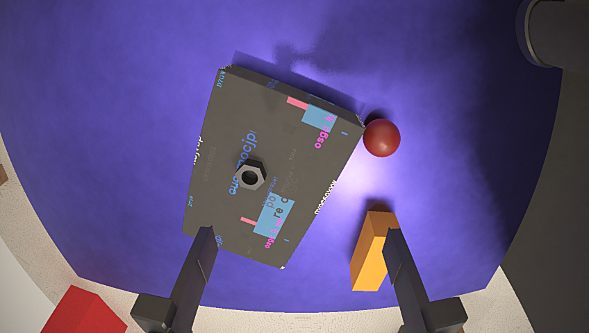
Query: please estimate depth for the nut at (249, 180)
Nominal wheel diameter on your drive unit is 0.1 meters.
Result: 0.25 meters.
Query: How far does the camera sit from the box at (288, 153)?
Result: 0.24 meters.
